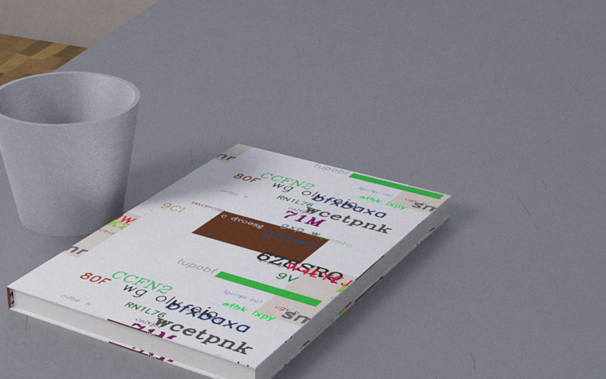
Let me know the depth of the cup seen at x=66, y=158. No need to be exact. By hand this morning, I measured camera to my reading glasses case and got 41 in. approx. 31 in
